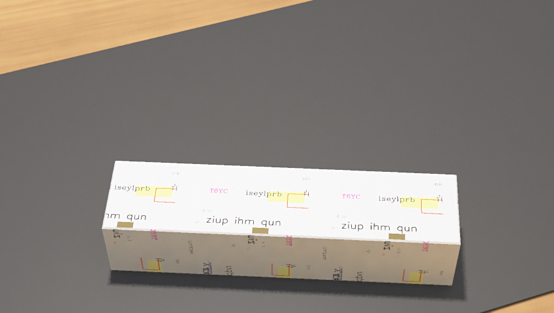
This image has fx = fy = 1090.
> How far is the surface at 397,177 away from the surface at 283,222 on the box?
About 2.7 inches, straight-line.
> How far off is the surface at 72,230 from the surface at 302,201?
About 5.3 inches apart.
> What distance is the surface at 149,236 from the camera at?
It's roughly 22.6 inches from the lens.
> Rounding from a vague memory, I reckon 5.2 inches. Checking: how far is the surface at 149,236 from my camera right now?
22.6 inches or so.
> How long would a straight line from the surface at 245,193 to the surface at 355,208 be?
Straight line: 2.3 inches.
